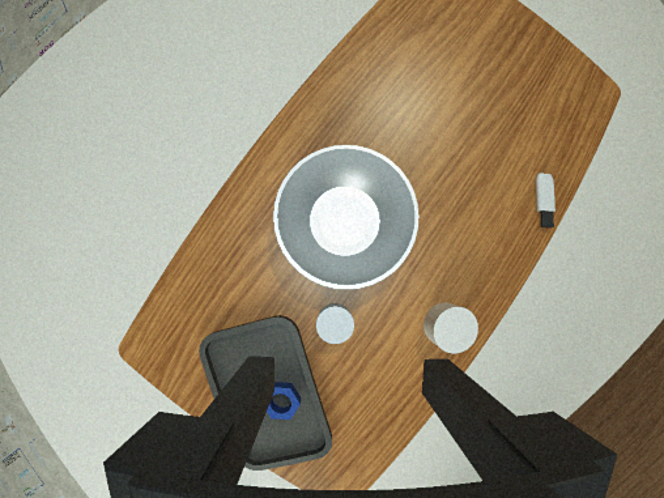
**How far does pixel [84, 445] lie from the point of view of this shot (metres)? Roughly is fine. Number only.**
0.36

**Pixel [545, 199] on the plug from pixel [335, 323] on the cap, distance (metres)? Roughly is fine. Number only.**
0.25

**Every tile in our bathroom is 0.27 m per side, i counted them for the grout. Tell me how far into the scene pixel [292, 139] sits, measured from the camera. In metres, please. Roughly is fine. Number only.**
0.37

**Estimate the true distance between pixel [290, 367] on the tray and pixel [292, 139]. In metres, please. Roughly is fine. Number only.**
0.22

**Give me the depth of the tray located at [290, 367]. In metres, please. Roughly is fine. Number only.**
0.36

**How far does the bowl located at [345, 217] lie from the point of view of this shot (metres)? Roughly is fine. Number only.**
0.36

